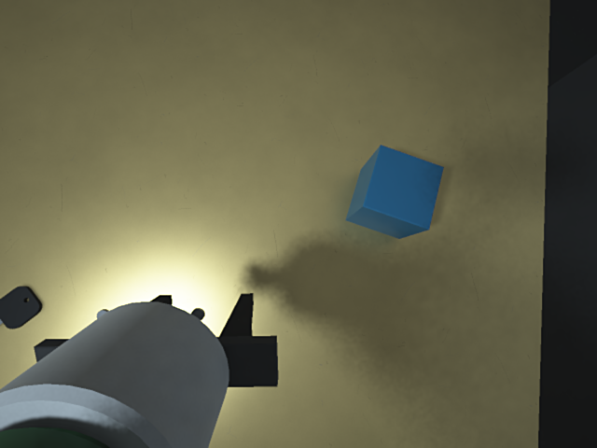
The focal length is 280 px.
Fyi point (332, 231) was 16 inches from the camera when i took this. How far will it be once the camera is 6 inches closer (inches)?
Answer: 10 inches
